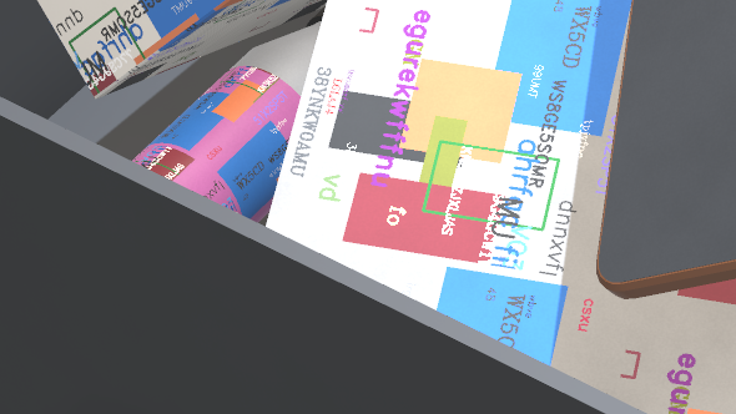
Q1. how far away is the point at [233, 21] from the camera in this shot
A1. 106 centimeters

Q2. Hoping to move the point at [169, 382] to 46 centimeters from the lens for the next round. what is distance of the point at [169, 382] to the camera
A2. 94 centimeters

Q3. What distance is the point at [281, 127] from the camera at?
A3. 109 centimeters

